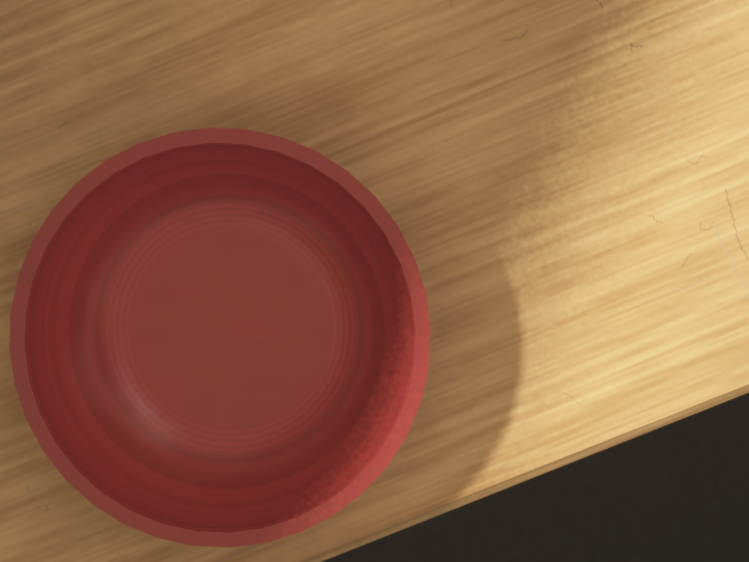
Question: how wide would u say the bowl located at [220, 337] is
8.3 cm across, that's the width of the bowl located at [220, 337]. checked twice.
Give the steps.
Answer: Real size = 8.3 cm (as stated)
Answer: 8.3 cm
